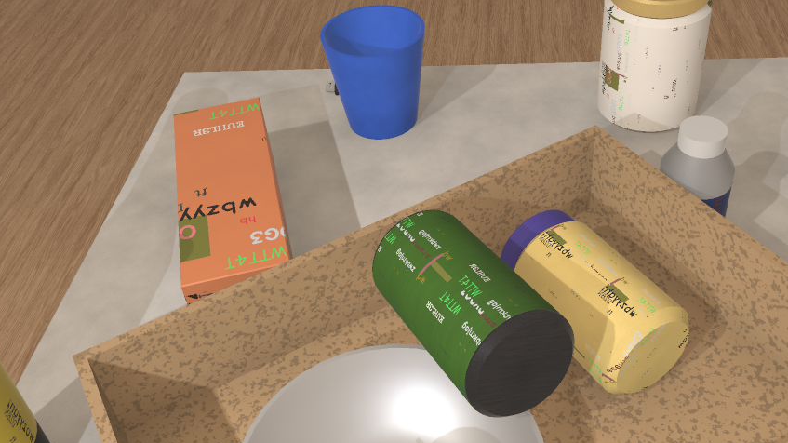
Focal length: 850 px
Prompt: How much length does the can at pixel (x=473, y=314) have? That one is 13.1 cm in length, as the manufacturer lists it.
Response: 13.1 cm

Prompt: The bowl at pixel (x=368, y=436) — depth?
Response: About 50.3 cm

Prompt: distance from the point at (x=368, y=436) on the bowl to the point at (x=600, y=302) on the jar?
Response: About 15.8 cm

